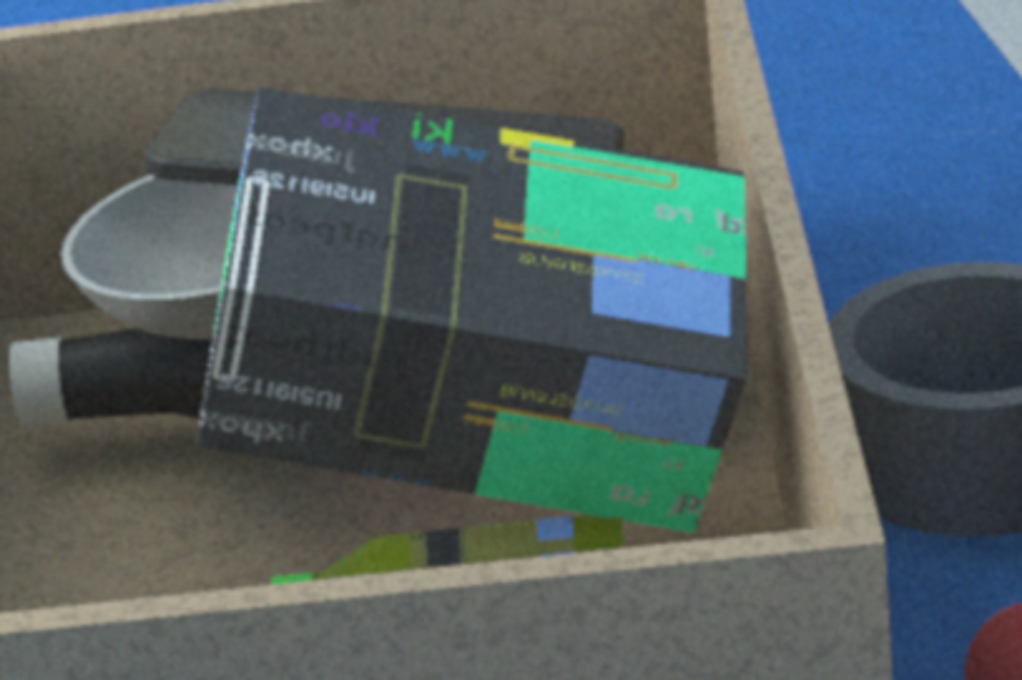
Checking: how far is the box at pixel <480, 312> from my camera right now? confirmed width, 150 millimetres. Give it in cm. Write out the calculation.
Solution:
True size: about 15.0 cm, as given
Edges: (227, 266), (744, 356)
Size in pixels = sqrt((744 - 227)^2 + (356 - 266)^2) = 525 px
Focal length: about 3340 px
Distance = focal length * true size / size in pixels = 3340 * 15.0 / 525 = 95.4 cm
